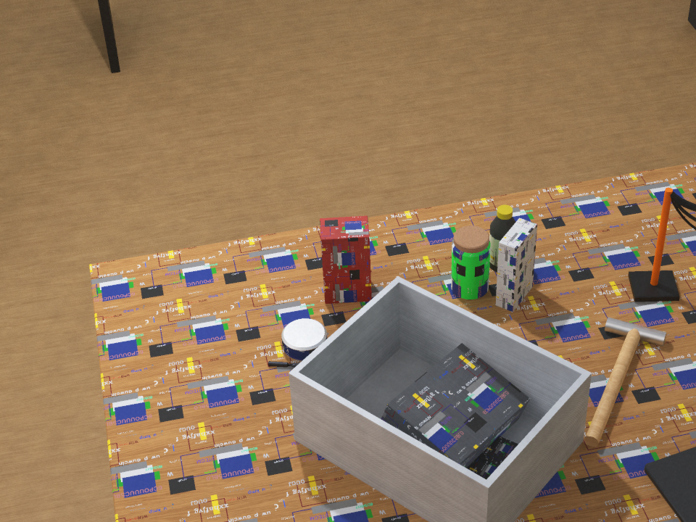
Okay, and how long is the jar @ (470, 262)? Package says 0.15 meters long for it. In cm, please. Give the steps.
Real span = 15.0 cm (given)
There's nothing to calculate: the length is 15.0 cm.
